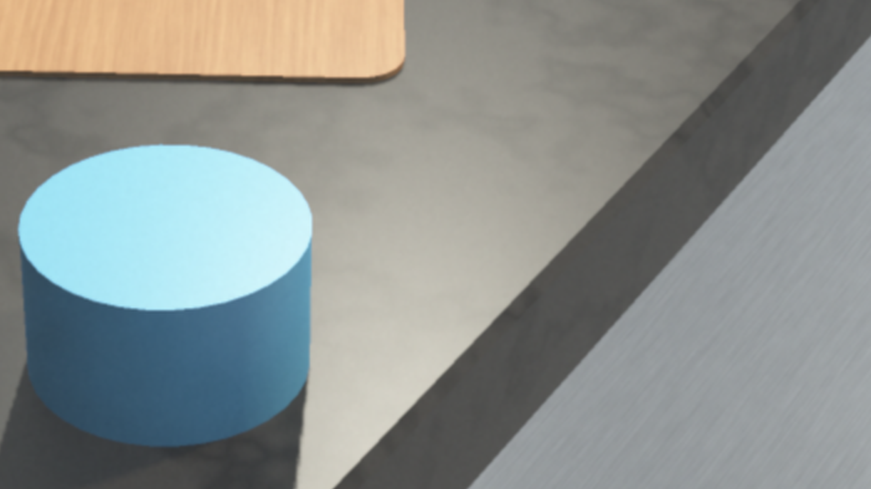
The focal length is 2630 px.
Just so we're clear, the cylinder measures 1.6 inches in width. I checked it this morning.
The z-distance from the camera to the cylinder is 14.3 inches.
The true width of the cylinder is 1.6 inches.
